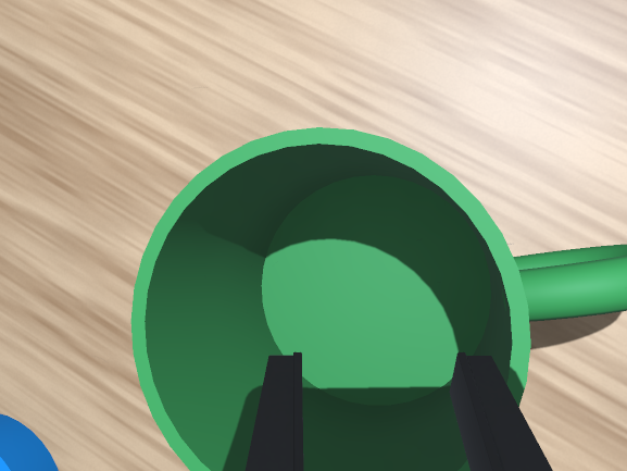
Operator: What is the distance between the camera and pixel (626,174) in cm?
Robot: 17.8 cm
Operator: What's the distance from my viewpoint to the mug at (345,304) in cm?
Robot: 19.2 cm
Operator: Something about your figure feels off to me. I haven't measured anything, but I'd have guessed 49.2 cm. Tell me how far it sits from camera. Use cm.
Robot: 19.2 cm
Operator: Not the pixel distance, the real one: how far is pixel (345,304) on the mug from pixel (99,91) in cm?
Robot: 11 cm
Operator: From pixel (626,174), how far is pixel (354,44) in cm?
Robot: 8.7 cm
